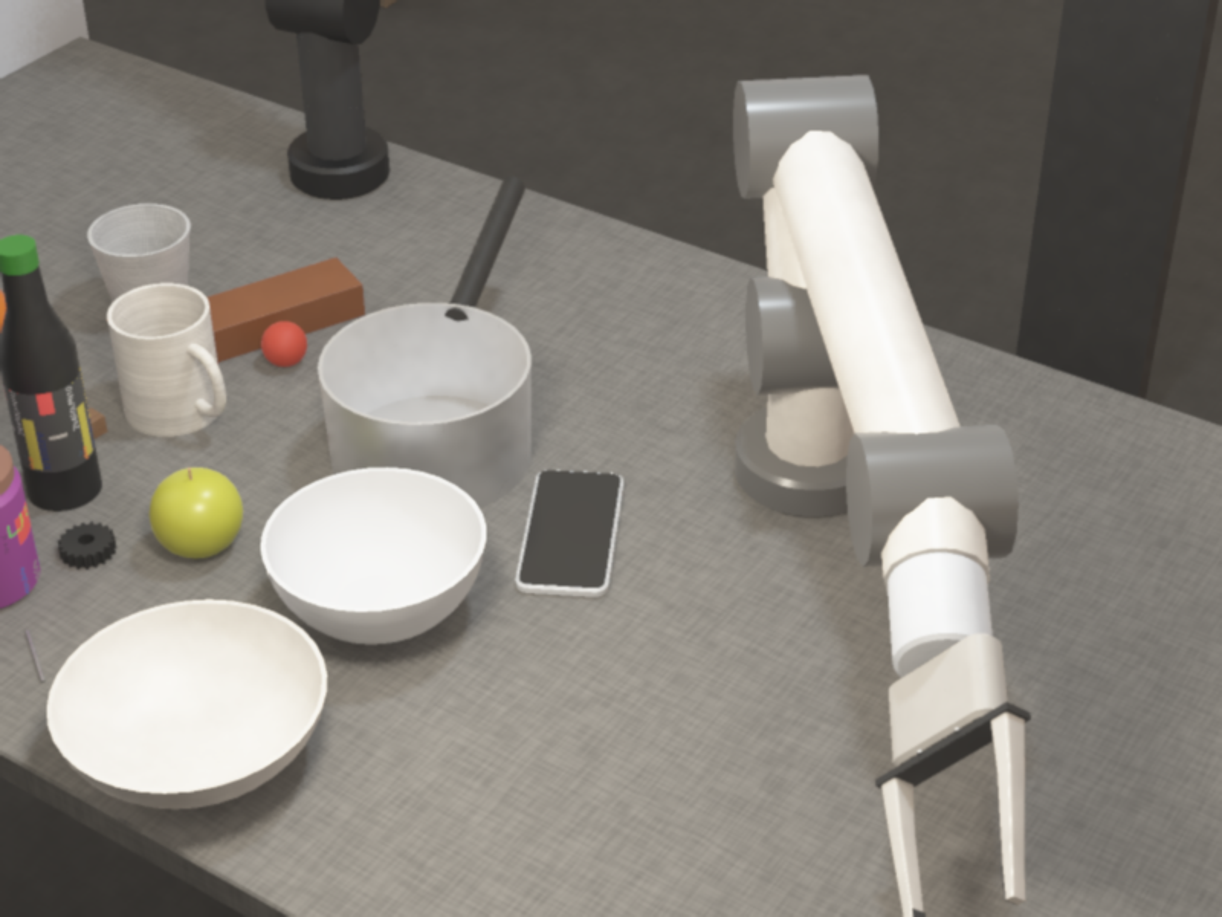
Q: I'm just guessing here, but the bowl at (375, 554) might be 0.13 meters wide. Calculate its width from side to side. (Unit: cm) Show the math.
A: Distance ≈ 157.4 cm
Edges: (263, 555), (483, 555)
Span in the image = 483 - 263 = 220 px
Focal length ≈ 2120 px
Physical span = distance * span in the image / focal length = 157.4 * 220 / 2120 = 16.3 cm
